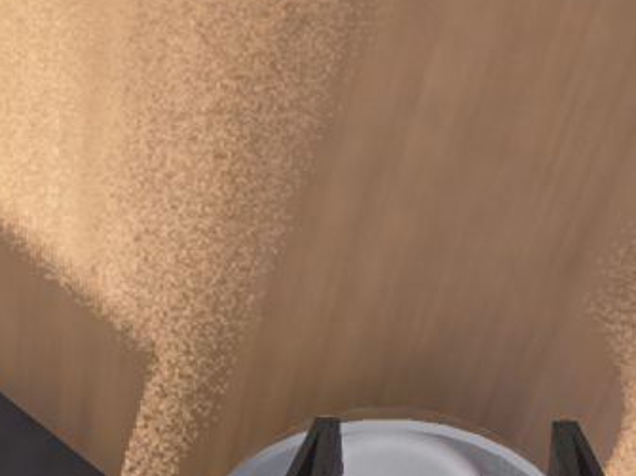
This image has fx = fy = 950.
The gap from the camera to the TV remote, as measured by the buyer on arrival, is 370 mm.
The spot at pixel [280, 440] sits 228 mm from the camera.
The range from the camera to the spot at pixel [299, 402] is 256 mm.
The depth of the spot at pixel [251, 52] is 208 mm.
